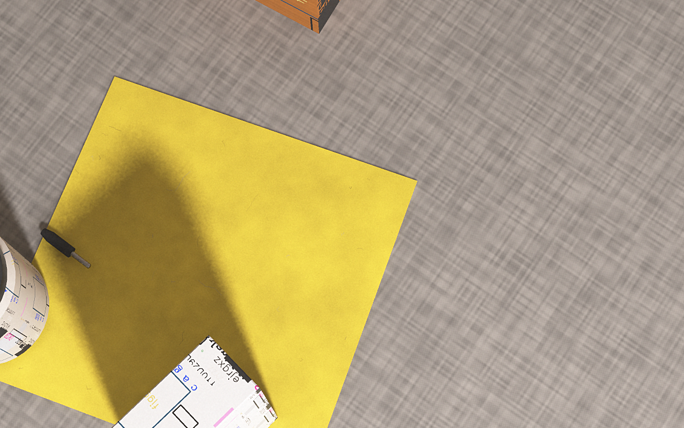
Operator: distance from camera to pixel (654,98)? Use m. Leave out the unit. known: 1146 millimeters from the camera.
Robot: 1.146
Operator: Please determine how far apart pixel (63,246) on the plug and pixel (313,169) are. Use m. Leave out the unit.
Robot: 0.243
